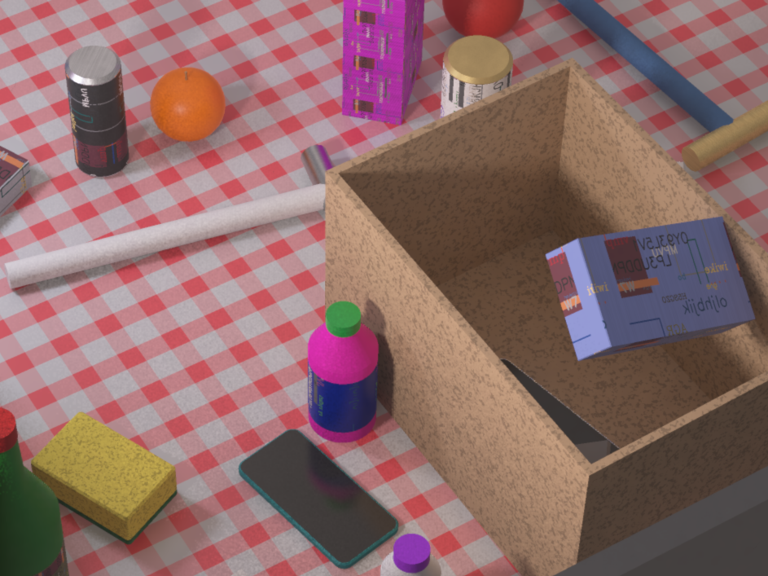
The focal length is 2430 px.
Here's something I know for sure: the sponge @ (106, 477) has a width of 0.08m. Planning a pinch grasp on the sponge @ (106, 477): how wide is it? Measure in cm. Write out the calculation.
Physical size ≈ 8.0 cm (your figure)
There's nothing to calculate: the width is 8.0 cm.
